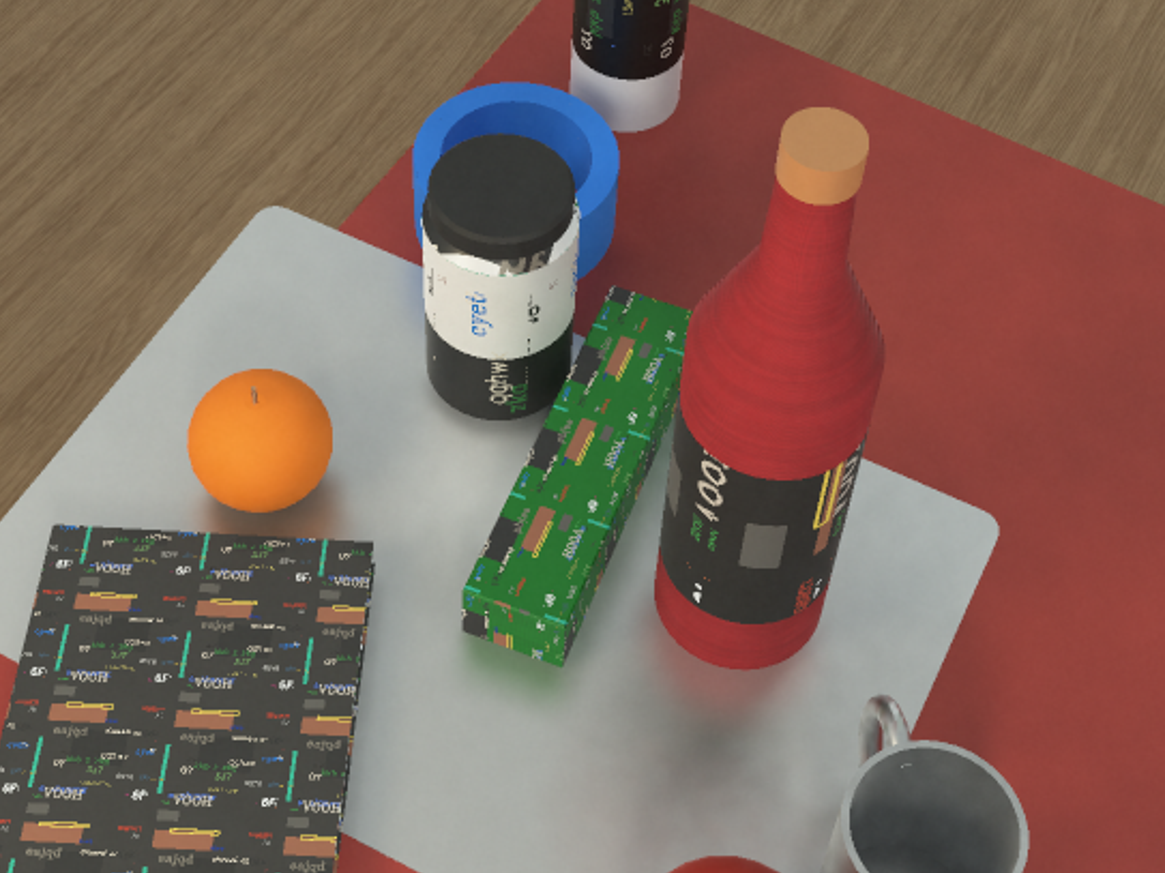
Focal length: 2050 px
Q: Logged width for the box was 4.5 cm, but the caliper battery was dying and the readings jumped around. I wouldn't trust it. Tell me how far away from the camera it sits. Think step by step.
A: True span: about 5.2 cm
Edge pixels: (530, 450), (637, 497)
Apparent span = sqrt((637 - 530)^2 + (497 - 450)^2) = 117 px
Distance from the camera = focal length * true span / apparent span = 2050 * 5.2 / 117 = 91.1 cm
